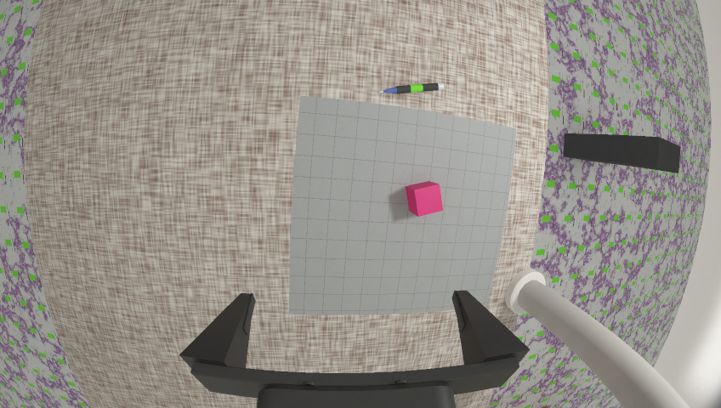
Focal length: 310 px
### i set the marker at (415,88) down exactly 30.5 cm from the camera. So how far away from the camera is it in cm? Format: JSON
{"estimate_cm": 30.5}

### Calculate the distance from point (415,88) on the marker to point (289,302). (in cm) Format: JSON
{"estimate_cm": 26.8}

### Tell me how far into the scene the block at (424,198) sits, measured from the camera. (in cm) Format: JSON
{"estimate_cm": 30.7}

